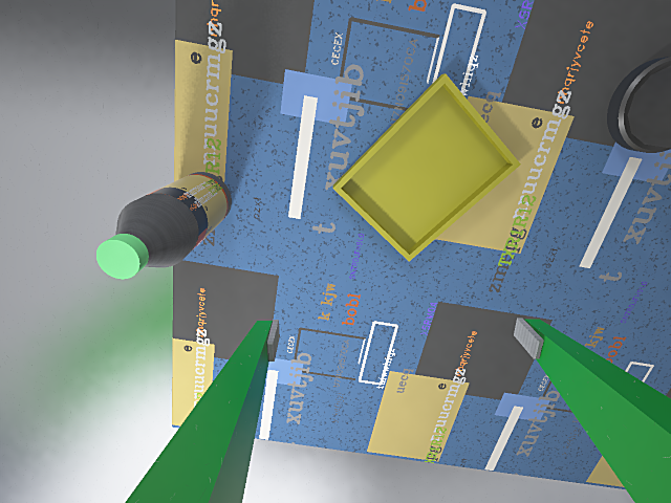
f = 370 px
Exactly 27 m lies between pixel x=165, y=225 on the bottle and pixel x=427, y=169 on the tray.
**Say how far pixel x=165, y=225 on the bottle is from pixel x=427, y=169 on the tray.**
I think there's been a mix-up: it looks like 27 centimeters, not 27 m.

